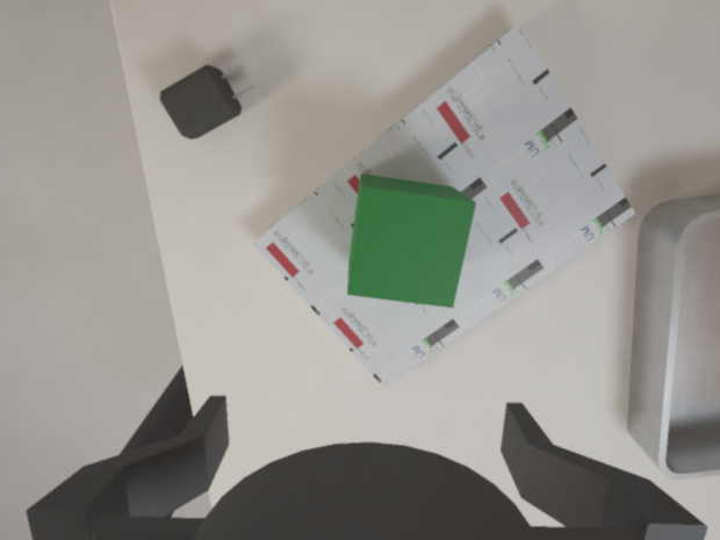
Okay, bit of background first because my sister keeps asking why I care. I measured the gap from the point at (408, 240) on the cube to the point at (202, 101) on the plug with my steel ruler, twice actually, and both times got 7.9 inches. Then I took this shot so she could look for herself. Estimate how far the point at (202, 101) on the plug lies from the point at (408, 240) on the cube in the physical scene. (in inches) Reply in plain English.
It comes to 7.9 inches.
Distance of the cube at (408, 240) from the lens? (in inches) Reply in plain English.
It's 12.9 inches away.
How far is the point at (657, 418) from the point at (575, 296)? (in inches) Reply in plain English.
5.7 inches
